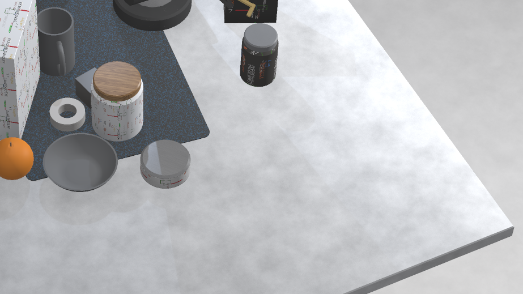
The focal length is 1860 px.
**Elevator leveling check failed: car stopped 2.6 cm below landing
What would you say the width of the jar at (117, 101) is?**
Roughly 9 cm.

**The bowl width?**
I'd estimate 12 cm.

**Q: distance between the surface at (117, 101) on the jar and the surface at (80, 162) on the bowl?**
Around 13 cm.

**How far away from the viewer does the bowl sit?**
The camera is 315 cm from the bowl.

